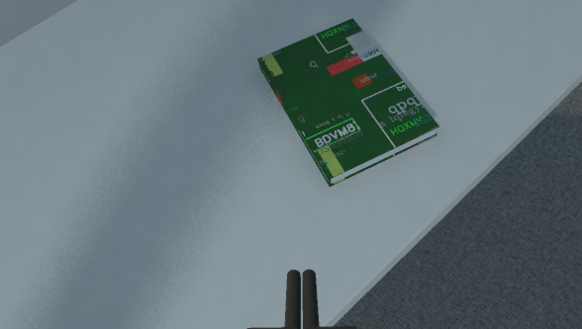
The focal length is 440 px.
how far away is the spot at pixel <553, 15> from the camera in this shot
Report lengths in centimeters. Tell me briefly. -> 48.9 cm from the camera.
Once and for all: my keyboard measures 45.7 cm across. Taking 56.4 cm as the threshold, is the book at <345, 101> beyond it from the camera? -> no
